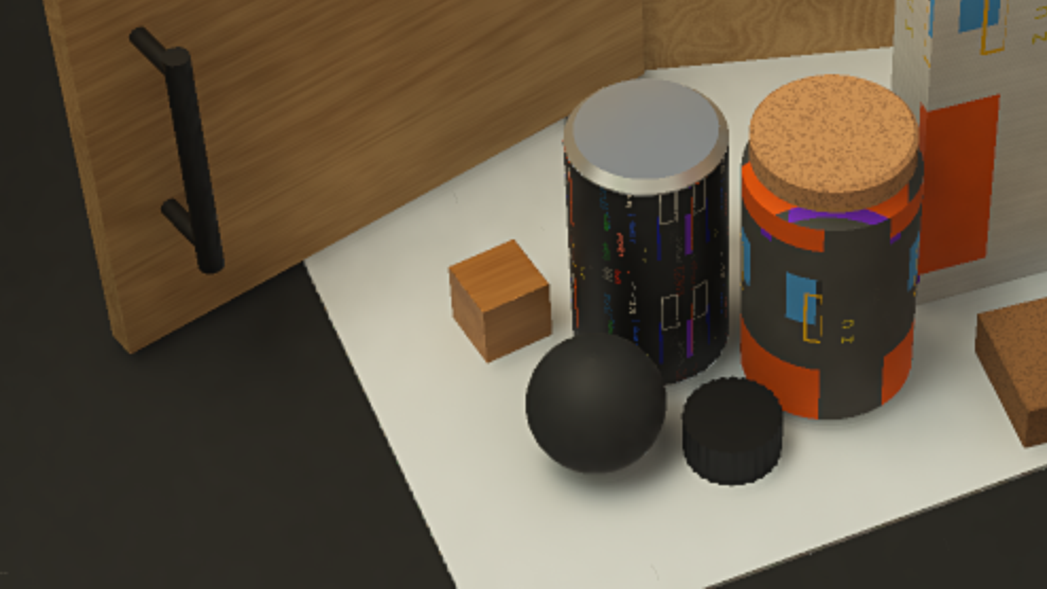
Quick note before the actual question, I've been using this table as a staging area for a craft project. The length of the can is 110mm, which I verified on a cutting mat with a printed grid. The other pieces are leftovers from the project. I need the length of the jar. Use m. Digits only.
0.141
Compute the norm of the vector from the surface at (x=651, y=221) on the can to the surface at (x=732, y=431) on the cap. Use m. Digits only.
0.093
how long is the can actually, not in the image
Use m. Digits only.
0.11
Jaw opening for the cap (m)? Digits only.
0.038
